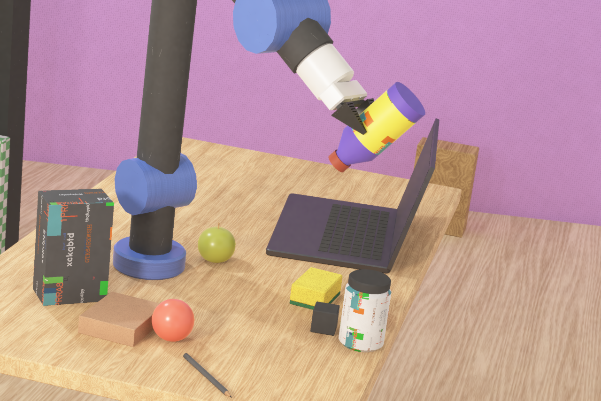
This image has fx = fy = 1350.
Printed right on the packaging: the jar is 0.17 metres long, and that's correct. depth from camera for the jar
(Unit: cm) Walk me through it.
True span ≈ 17.0 cm, as given
Opposite edges: (359, 351), (371, 270)
Span in pixels = sqrt((371 - 359)^2 + (351 - 270)^2) = 82 px
Distance = focal length * true span / span in pixels = 1350 * 17.0 / 82 = 279.9 cm
